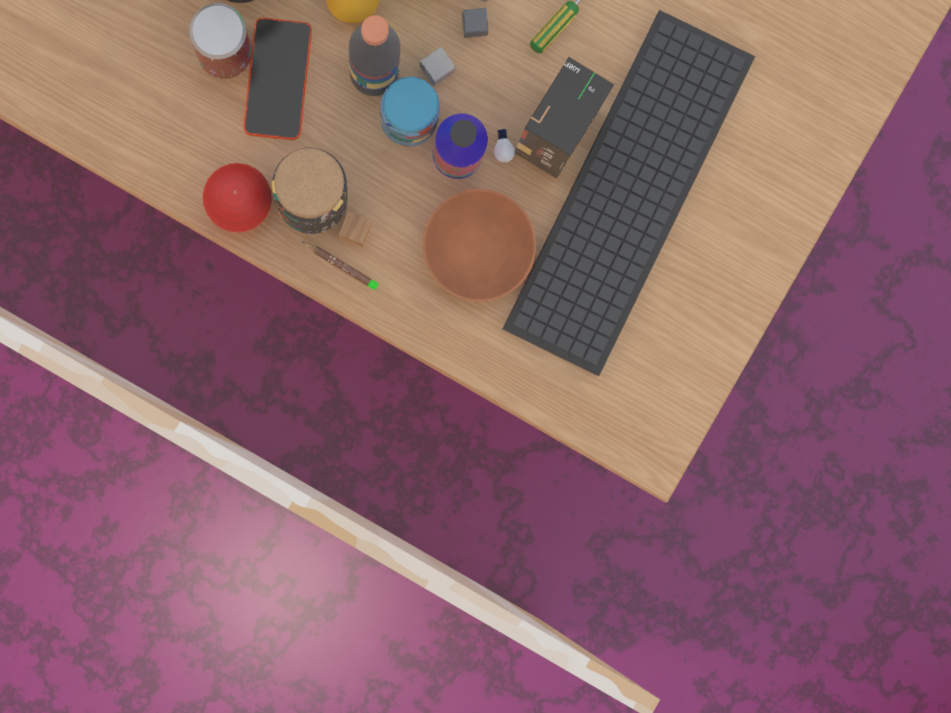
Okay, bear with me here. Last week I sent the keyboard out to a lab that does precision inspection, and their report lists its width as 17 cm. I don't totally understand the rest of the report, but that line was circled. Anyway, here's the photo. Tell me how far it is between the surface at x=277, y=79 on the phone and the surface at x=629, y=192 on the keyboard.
Around 60 cm.
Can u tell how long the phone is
Around 19 cm.
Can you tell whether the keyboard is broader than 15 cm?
Yes.
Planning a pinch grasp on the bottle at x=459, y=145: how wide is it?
Around 8 cm.
